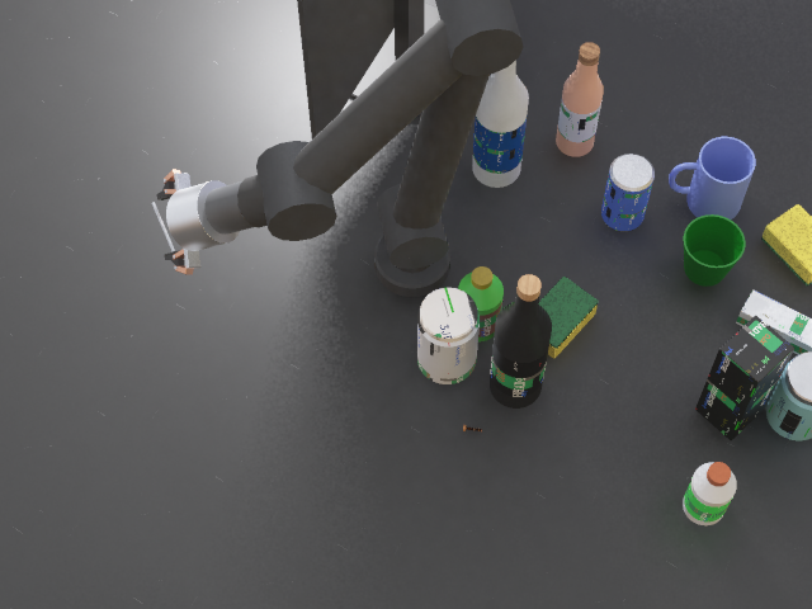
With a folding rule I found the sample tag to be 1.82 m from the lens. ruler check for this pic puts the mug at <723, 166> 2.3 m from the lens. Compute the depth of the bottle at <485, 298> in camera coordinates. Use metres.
Approximately 2.11 m

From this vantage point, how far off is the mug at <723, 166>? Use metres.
2.3 m

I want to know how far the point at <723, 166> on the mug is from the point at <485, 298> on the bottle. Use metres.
Approximately 0.46 m

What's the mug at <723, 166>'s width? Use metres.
Approximately 0.12 m

